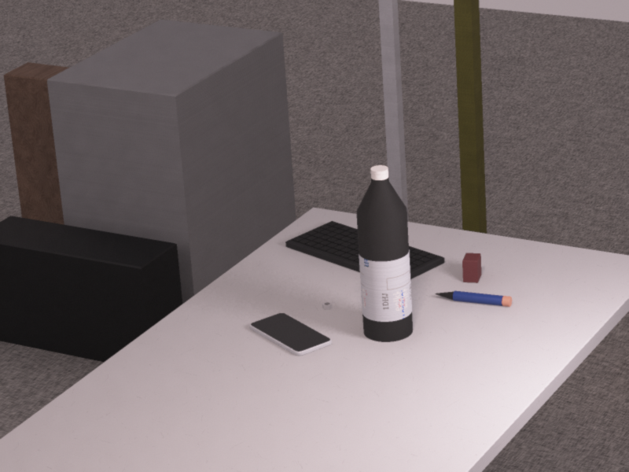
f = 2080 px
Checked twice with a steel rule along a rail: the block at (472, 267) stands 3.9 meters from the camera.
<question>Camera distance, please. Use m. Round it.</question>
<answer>3.9 meters.</answer>
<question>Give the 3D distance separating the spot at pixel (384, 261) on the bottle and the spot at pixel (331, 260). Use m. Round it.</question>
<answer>0.4 meters.</answer>
